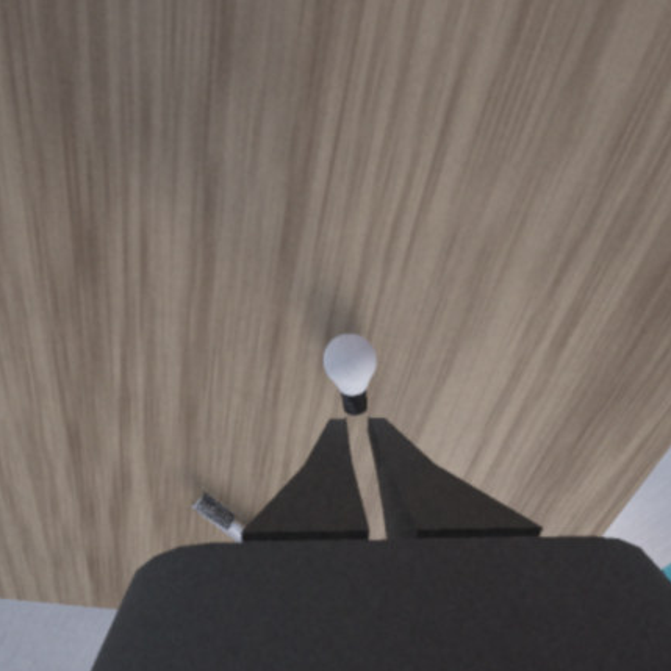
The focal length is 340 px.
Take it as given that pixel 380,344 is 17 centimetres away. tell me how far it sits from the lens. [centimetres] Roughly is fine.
17 centimetres
